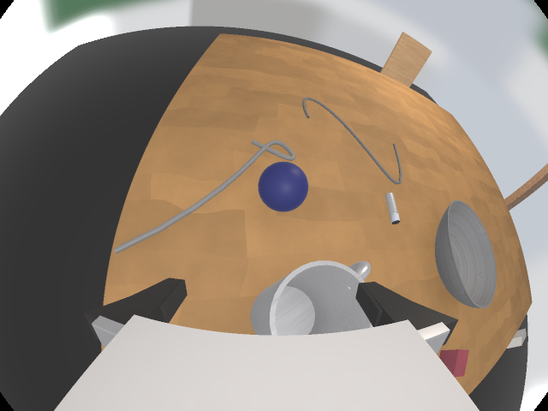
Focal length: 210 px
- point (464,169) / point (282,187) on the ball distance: 0.706 meters
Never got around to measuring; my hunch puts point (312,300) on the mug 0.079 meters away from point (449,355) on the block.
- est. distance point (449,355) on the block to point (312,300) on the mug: 0.251 meters
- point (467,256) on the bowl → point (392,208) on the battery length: 0.22 meters
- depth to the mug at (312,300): 0.194 meters
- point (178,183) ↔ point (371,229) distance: 0.263 meters
